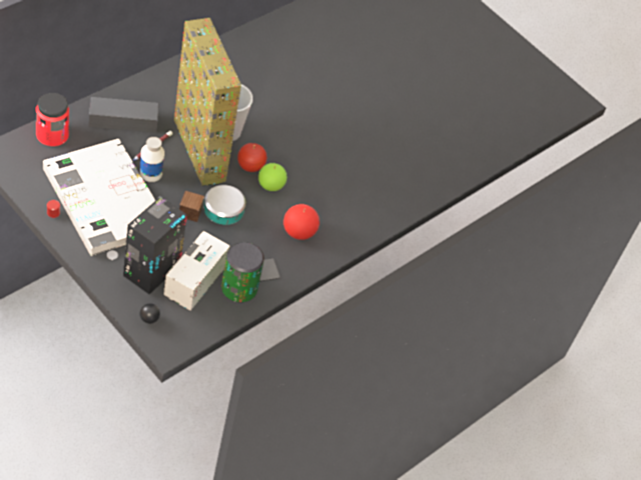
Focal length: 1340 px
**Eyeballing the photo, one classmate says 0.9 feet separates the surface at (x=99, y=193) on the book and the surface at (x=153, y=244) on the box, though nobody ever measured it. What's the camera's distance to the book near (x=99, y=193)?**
9.1 feet

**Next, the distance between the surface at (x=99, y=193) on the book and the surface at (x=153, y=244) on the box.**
1 foot

